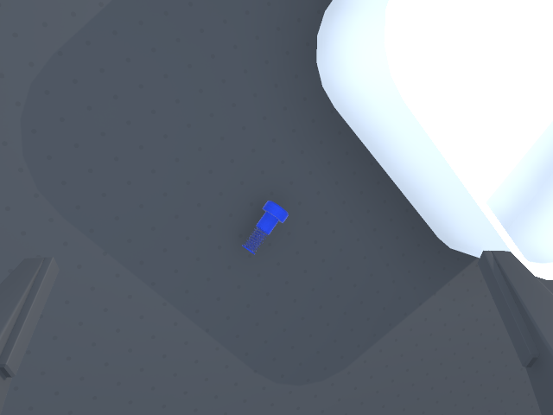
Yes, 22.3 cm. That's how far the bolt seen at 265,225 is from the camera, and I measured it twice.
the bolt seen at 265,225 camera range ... 22.3 cm
